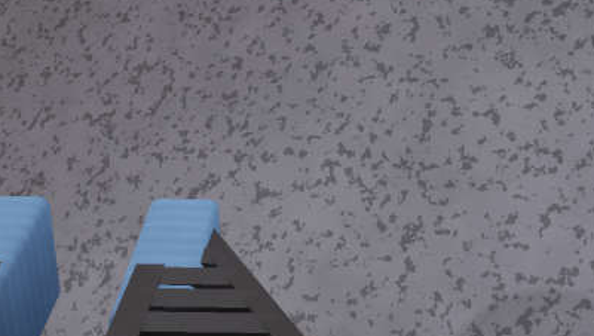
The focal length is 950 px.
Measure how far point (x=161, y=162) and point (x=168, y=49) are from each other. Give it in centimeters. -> 7.1 cm
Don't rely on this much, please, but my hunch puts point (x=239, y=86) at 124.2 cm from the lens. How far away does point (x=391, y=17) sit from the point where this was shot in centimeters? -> 48.4 cm
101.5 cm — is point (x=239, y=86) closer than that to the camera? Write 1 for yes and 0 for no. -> 1
